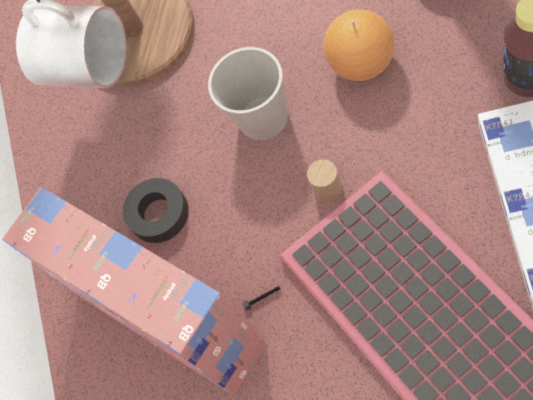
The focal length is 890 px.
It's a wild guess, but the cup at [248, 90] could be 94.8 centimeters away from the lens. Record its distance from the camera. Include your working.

Real span ≈ 9.3 cm
Opposite edges: (223, 57), (286, 123)
Span in pixels = √((286 − 223)² + (123 − 57)²) = 91 px
Distance from the camera = focal length × real span ÷ span in pixels = 890 × 9.3 ÷ 91 = 91.0 cm
